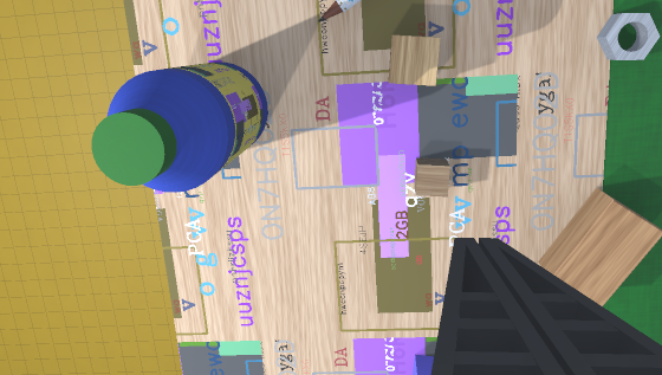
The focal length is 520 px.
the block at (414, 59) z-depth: 0.29 m.
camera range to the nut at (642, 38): 0.29 m.
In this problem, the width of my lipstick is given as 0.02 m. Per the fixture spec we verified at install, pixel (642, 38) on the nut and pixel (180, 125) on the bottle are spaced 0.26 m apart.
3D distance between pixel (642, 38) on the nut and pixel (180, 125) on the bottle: 0.26 m.
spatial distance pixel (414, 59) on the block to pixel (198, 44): 0.14 m.
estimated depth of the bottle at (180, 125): 0.23 m.
